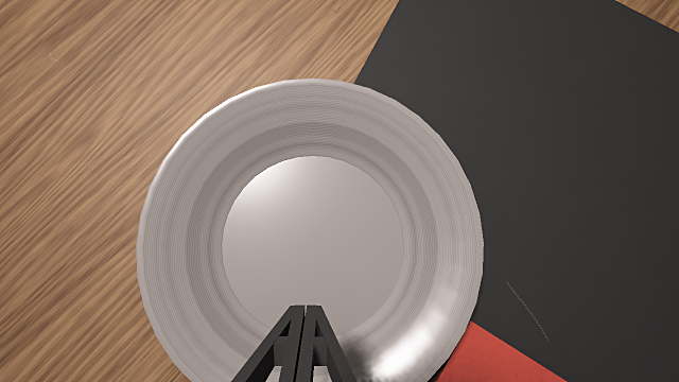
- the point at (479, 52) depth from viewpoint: 240 mm
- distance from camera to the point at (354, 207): 223 mm
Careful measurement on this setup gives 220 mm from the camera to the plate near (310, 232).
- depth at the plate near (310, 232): 220 mm
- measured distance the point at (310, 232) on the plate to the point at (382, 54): 103 mm
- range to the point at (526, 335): 222 mm
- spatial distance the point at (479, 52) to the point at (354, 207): 109 mm
